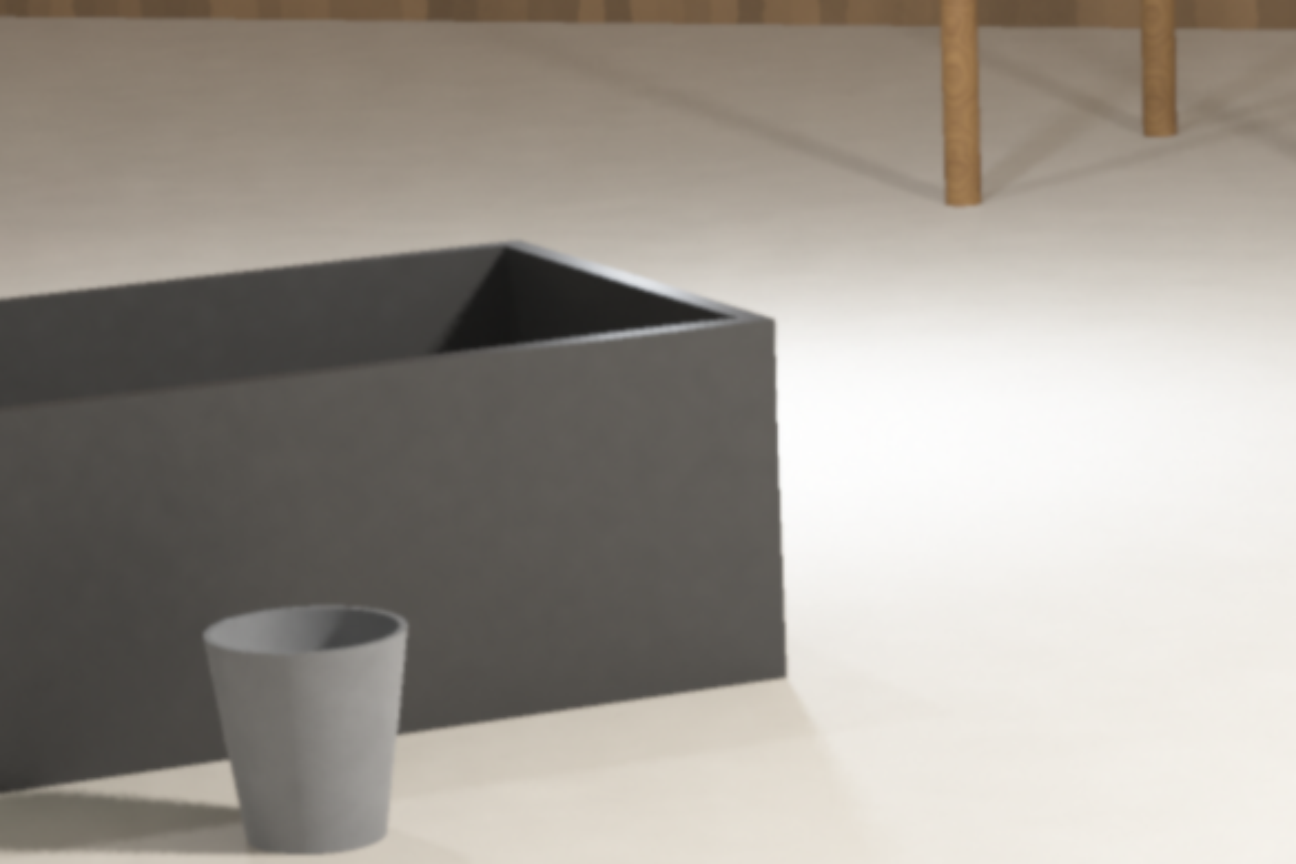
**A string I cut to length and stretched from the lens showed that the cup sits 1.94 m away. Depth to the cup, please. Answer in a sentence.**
You said it's 1.94 m.

